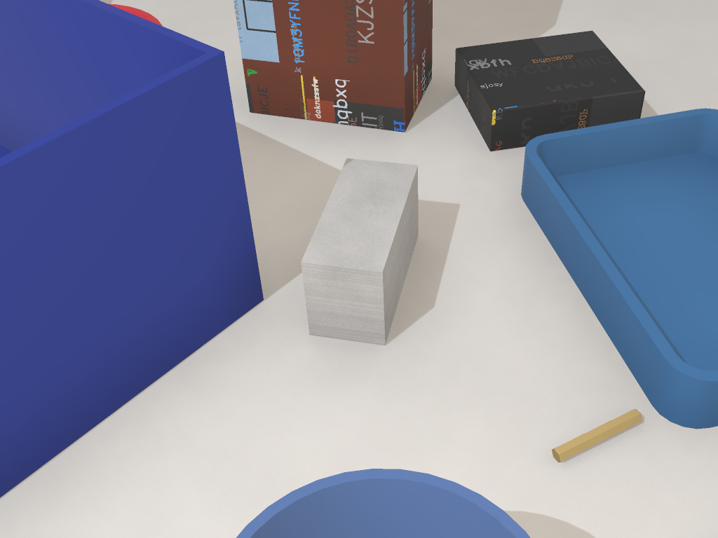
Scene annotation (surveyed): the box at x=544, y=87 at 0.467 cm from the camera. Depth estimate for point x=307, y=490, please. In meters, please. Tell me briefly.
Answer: Approximately 0.222 m.
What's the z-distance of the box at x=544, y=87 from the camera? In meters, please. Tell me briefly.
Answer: Roughly 0.467 m. The 0.467 cm figure must have the wrong number or unit.
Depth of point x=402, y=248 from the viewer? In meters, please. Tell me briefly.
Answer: 0.378 m from the camera.
